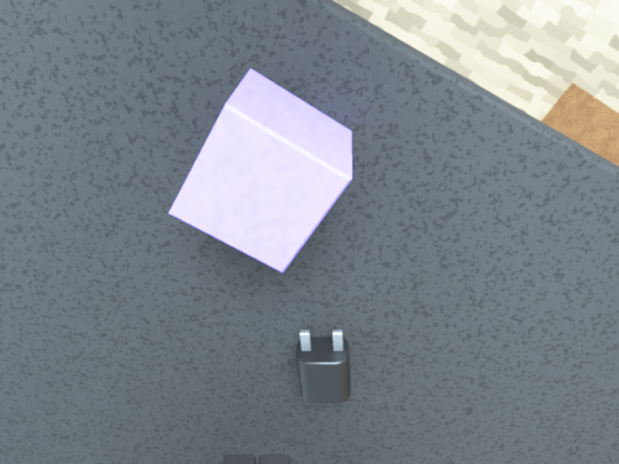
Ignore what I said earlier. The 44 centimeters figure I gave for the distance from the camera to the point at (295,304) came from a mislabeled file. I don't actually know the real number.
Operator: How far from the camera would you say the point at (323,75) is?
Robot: Estimated at 24.7 centimeters.
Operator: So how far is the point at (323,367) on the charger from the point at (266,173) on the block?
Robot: Just about 16.5 centimeters.
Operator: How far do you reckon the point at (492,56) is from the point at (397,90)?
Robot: Around 101 centimeters, point to point.
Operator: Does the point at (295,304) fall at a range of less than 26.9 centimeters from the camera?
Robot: No.
